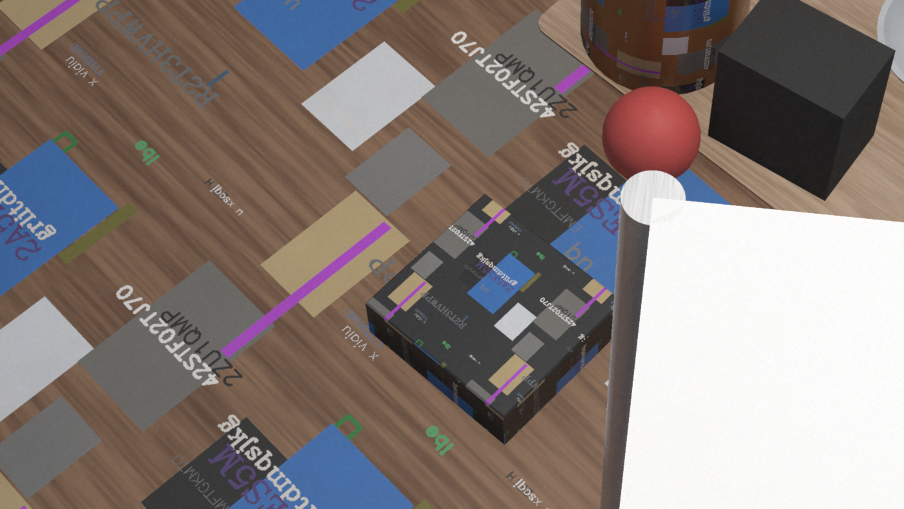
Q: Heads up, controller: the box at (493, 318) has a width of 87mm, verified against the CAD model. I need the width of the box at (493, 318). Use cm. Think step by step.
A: Actual size ≈ 8.7 cm (from the question)
There's nothing to calculate: the width is 8.7 cm.
